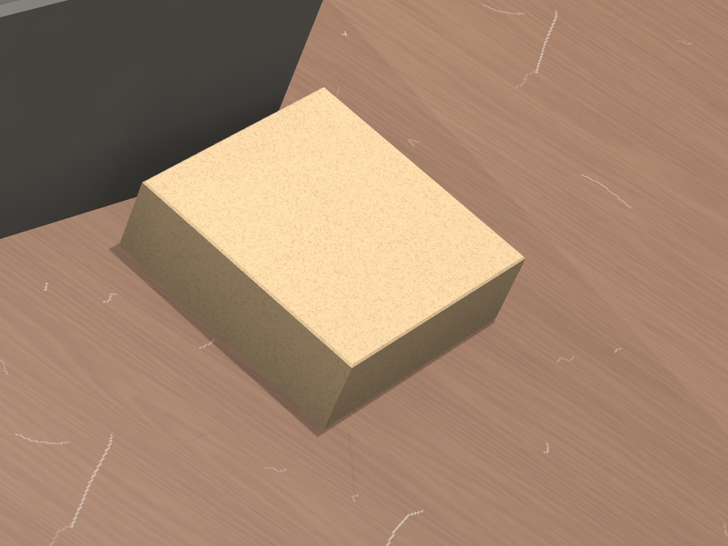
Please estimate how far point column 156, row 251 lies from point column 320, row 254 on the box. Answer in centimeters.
6.2 centimeters or so.

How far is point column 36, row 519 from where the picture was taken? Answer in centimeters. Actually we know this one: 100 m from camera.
It looks closer to 104 centimeters, so I'd double-check that 100 m.

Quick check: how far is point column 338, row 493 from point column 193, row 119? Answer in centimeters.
About 16 centimeters.

